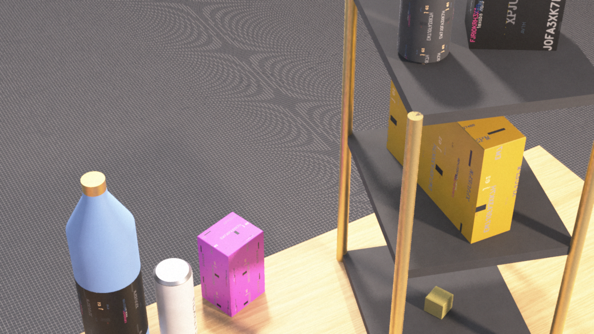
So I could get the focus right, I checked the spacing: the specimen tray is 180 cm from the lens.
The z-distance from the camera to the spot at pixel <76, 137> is 330 cm.
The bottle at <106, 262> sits 132.1 cm from the camera.
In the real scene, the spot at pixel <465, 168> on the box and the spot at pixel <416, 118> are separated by 17.3 cm, point to point.
